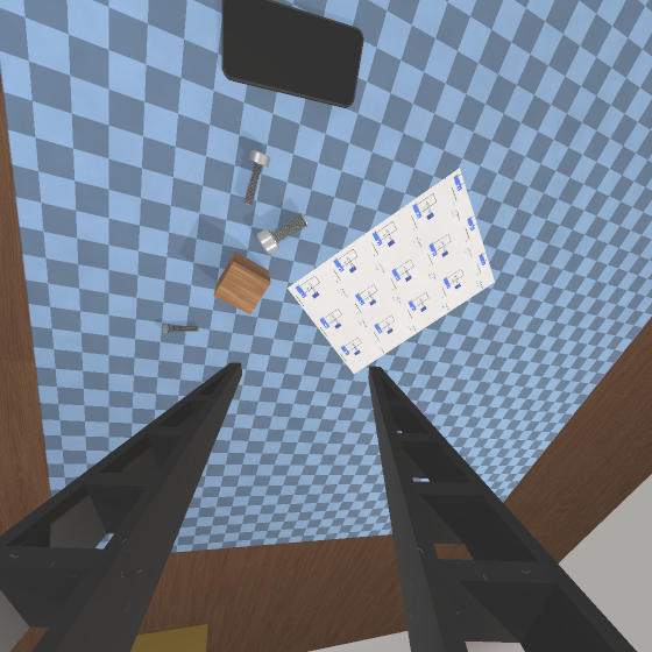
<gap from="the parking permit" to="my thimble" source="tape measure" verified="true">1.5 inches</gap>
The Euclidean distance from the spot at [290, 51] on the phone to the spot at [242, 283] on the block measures 10 inches.
